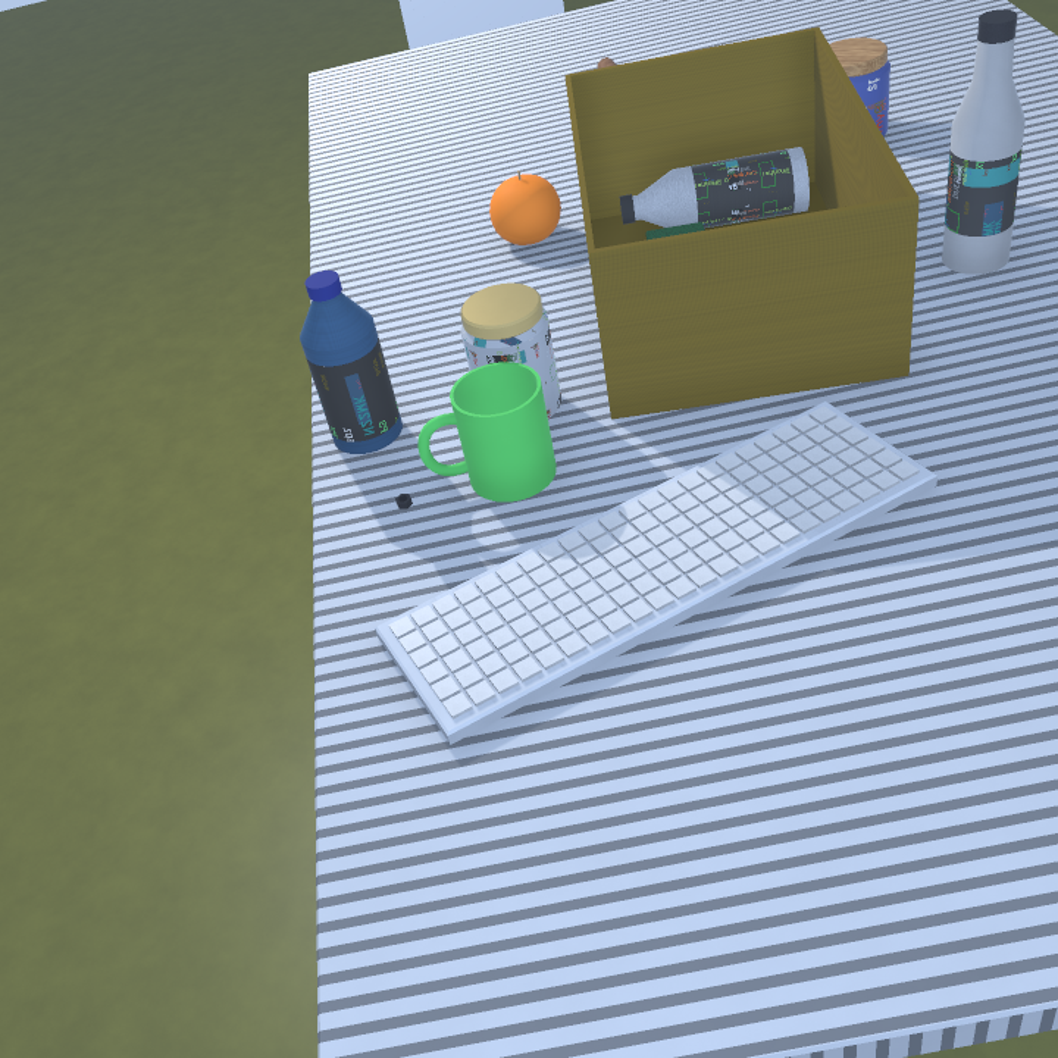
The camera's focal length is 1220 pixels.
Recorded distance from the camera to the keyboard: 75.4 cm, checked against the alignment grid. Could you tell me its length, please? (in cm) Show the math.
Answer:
Depth ≈ 75.4 cm (your figure)
Edges: (412, 686), (879, 437)
Apparent size = √((879 − 412)² + (686 − 437)²) = 529 px
Actual size = depth × apparent size ÷ focal length = 75.4 × 529 ÷ 1220 = 32.7 cm
